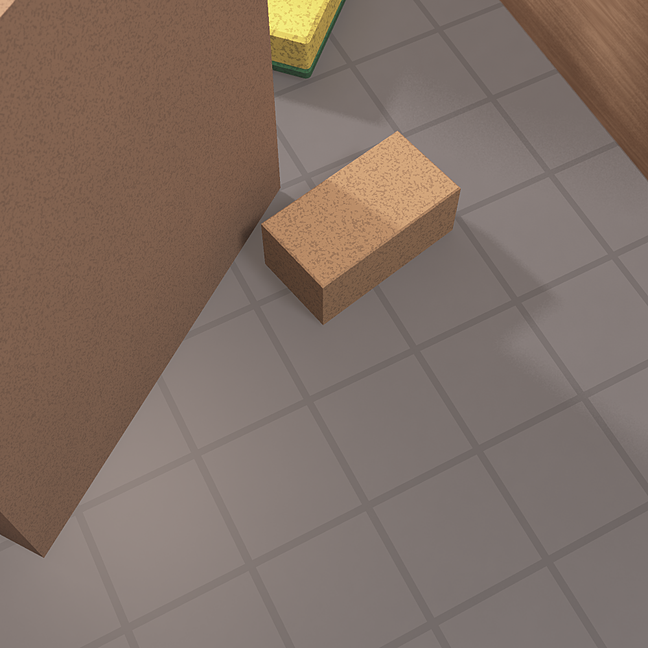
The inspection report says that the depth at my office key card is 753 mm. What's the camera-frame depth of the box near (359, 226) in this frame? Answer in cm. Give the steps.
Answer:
Real size ≈ 5.2 cm
Edges: (327, 178), (396, 270)
Apparent size = √((396 - 327)² + (270 - 178)²) = 115 px
Focal length ≈ 1010 px
Distance from the camera = focal length × real size / apparent size = 1010 × 5.2 / 115 = 45.7 cm
